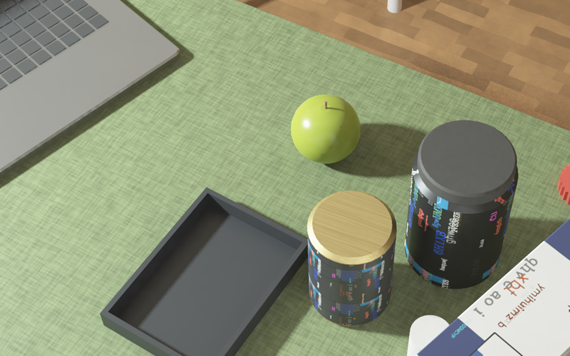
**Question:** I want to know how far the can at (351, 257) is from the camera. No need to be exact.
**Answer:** roughly 87 centimetres

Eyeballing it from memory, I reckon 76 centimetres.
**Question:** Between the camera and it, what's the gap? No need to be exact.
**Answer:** roughly 87 centimetres

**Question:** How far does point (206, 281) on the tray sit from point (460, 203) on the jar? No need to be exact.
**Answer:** roughly 25 centimetres

